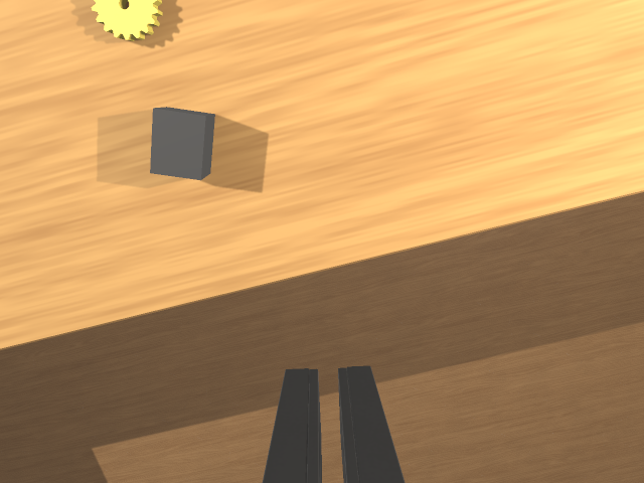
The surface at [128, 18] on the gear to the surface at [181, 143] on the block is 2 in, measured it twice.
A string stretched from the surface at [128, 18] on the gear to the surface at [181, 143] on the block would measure 2 in.
